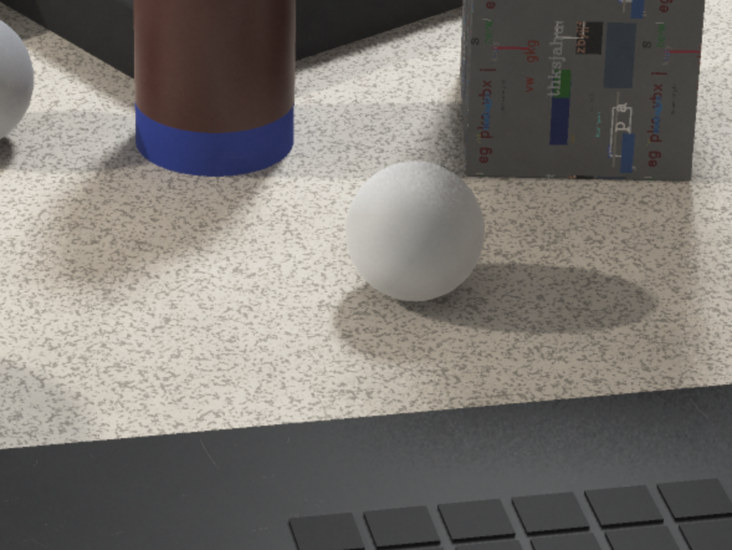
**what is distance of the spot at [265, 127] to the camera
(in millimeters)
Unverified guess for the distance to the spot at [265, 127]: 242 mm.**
994 mm

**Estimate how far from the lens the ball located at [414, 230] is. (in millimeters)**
904 mm

